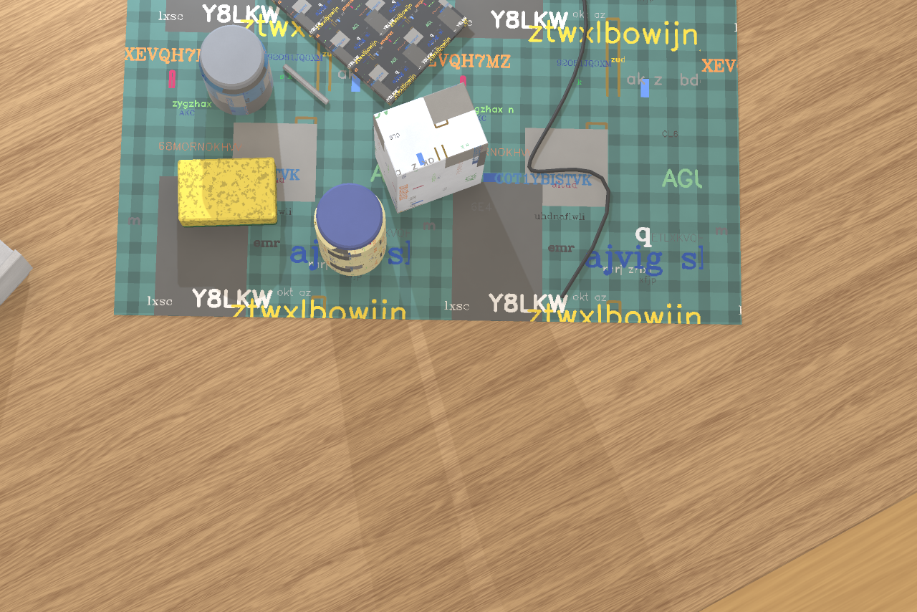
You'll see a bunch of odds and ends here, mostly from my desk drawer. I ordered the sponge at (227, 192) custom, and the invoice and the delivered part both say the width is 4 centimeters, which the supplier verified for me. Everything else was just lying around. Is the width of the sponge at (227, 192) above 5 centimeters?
No.
